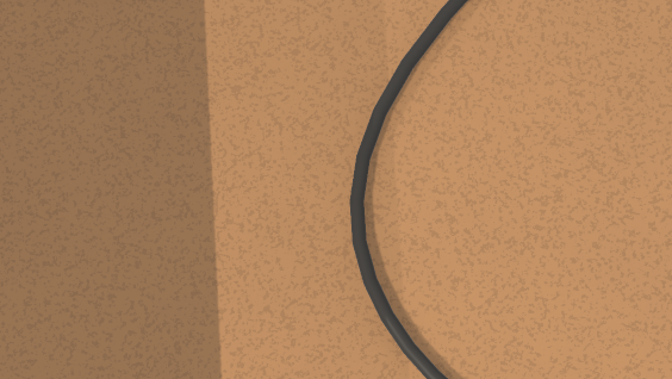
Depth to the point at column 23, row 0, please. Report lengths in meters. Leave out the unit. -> 1.59
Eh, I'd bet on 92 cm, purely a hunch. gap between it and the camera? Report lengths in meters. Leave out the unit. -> 1.59
